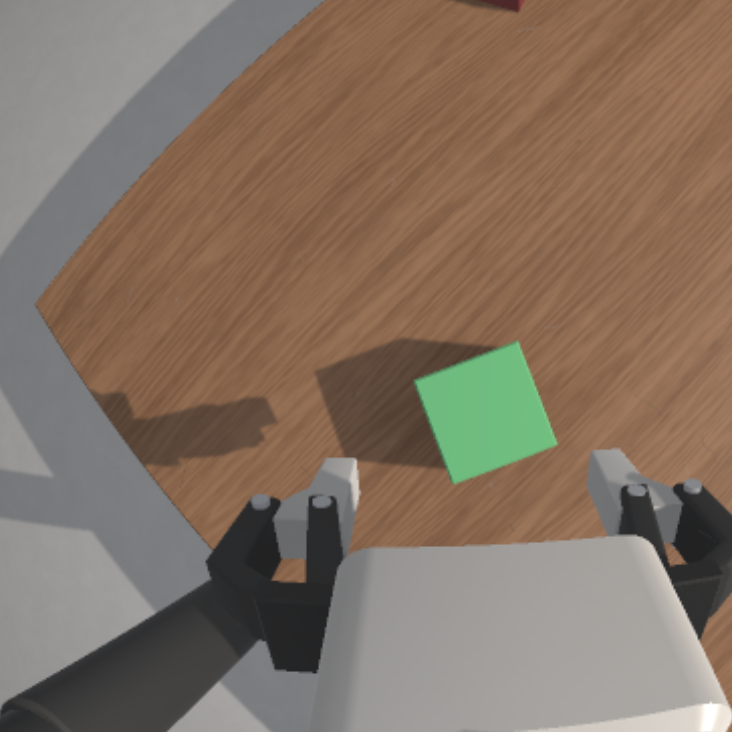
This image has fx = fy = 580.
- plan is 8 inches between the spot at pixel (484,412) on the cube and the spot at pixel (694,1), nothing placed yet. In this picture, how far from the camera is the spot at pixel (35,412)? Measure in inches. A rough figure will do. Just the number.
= 50
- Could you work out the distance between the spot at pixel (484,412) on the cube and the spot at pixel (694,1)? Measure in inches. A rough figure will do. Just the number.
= 11
